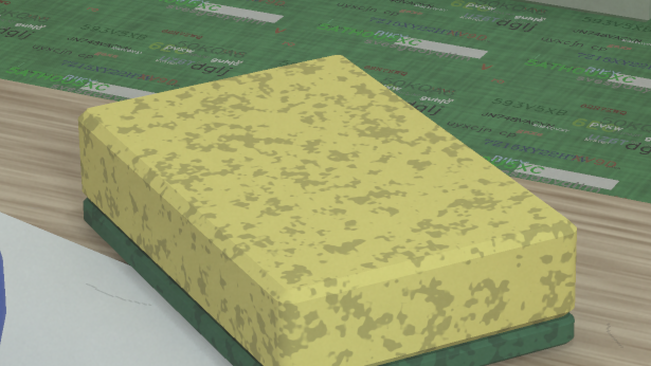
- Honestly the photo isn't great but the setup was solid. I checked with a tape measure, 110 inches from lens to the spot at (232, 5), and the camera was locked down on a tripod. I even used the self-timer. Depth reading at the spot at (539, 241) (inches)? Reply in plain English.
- 26 inches from the camera.
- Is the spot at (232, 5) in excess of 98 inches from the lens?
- yep
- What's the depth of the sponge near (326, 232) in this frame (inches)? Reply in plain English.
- Depth: 26.1 inches.
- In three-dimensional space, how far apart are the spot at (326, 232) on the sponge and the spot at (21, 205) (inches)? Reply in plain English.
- Straight line: 4.8 inches.
